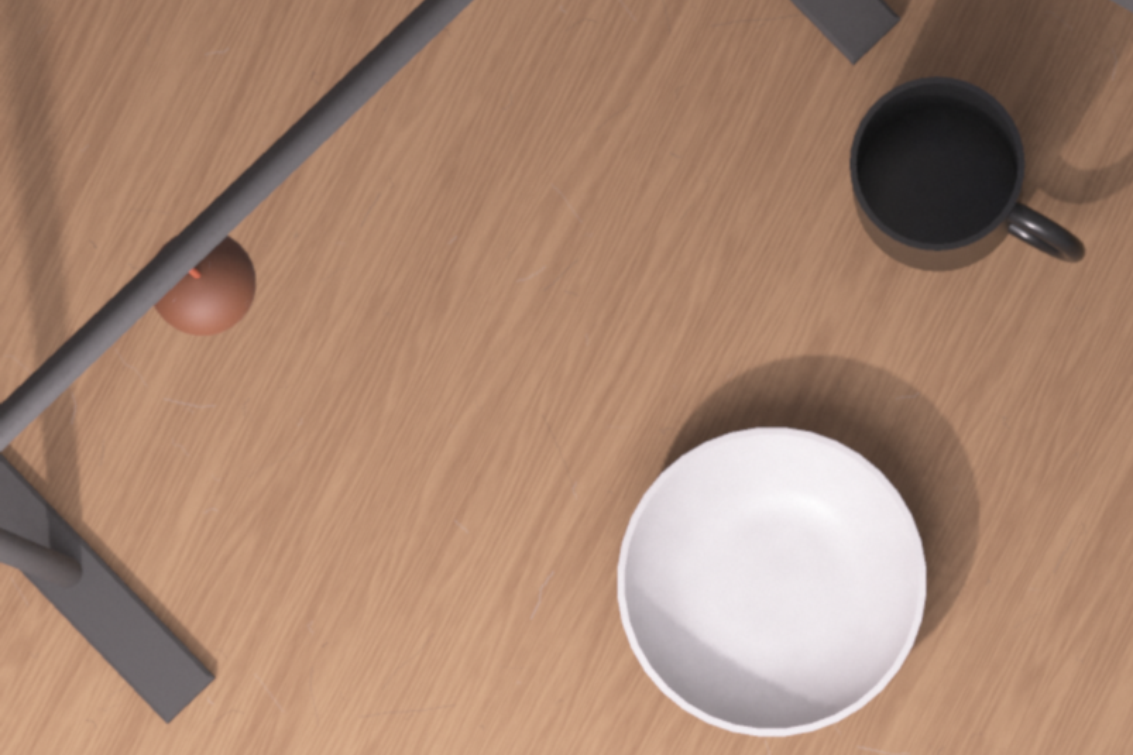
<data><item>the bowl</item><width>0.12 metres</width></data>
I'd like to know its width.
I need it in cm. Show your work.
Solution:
Actual size = 12.0 cm (your figure)
No estimate is needed, so the answer is 12.0 cm.
